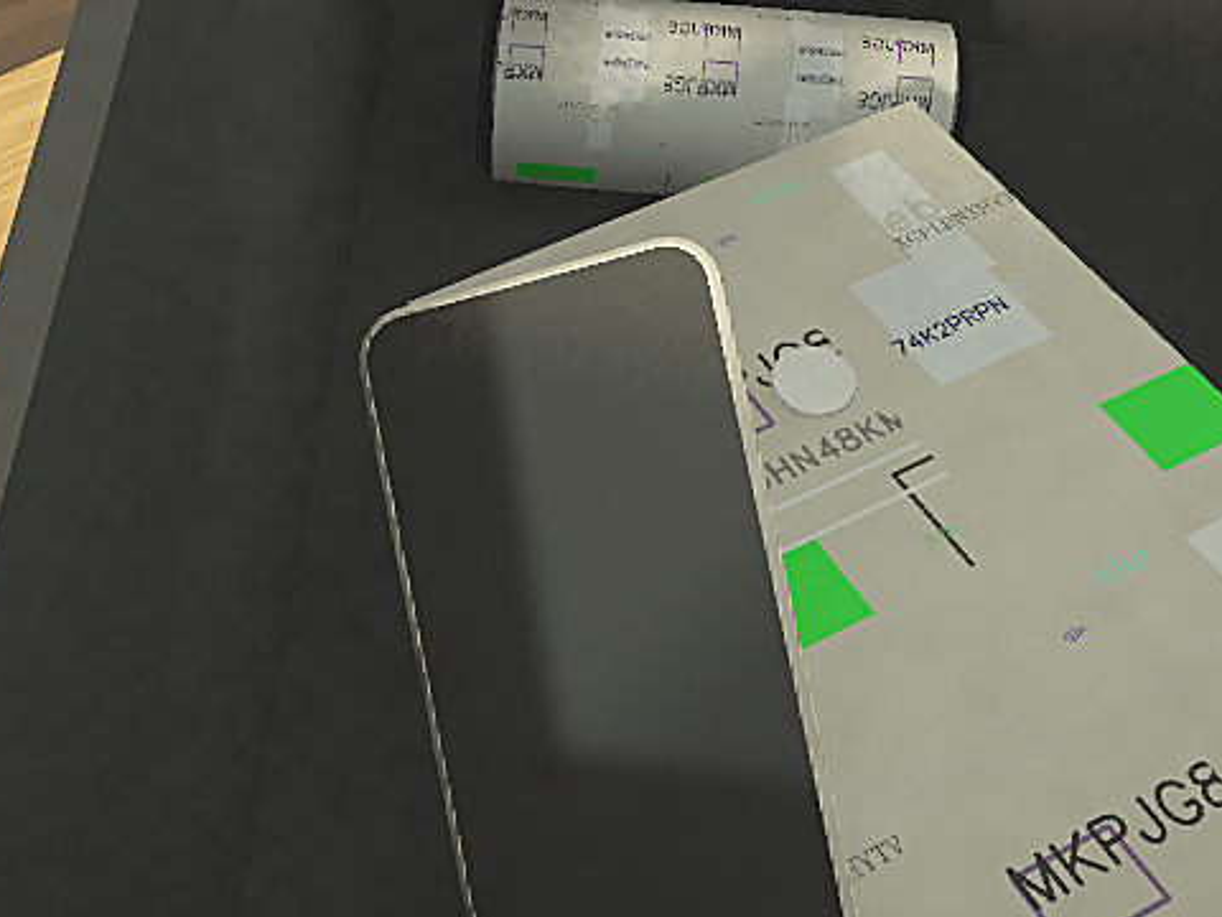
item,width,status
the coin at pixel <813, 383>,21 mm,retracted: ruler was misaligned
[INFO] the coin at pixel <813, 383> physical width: 18 mm
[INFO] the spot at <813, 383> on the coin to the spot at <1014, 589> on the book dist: 66 mm
